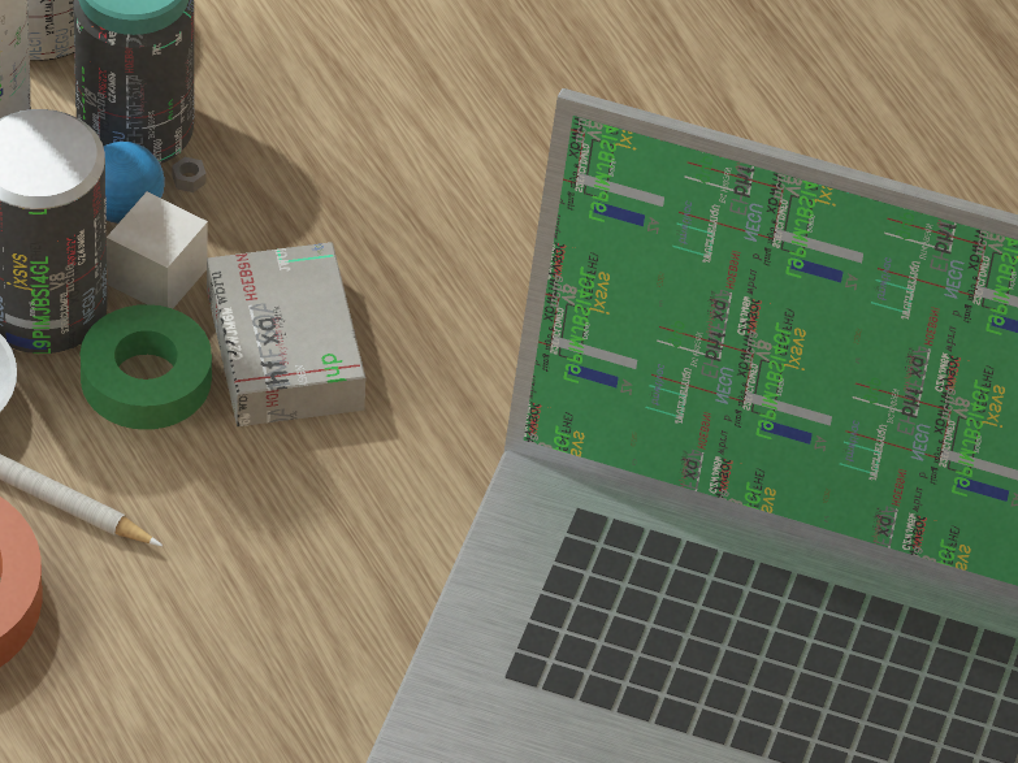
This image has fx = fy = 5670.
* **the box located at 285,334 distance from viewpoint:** 2.87 metres
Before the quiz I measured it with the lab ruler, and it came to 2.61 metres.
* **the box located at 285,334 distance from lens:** 2.61 metres
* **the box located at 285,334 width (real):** 0.06 metres
